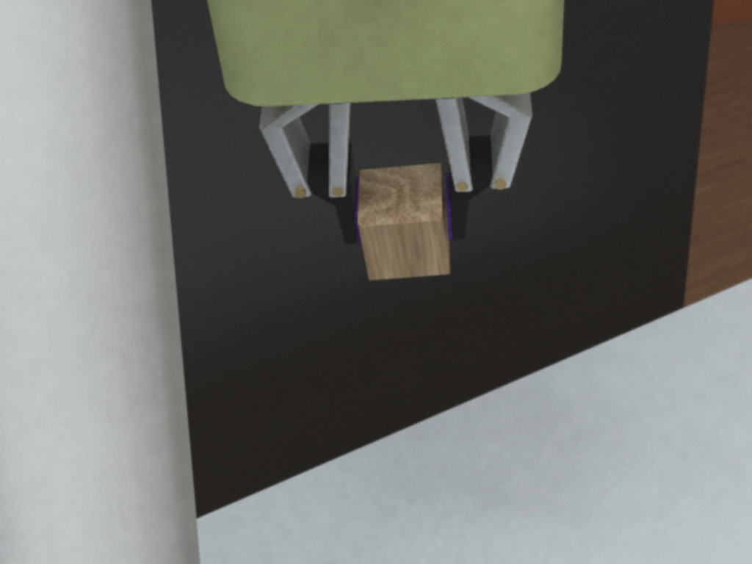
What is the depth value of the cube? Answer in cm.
50.2 centimeters from the camera.
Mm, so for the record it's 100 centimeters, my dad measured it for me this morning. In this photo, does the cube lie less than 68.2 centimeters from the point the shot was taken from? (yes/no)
no
